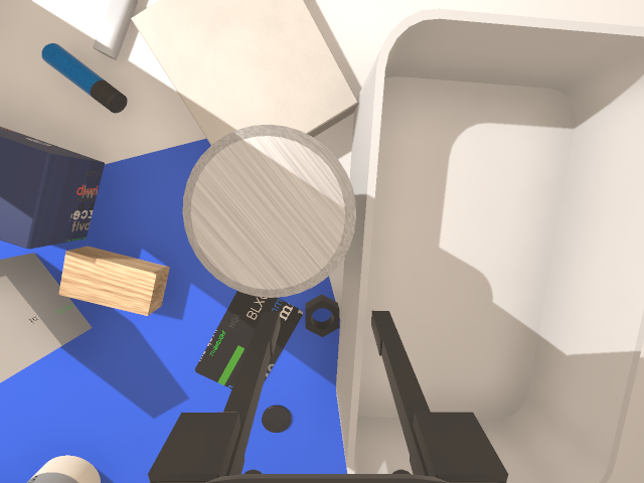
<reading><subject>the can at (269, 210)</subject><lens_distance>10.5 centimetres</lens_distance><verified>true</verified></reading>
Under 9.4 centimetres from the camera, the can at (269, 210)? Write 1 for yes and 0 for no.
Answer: 0
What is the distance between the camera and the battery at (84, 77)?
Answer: 23.1 centimetres
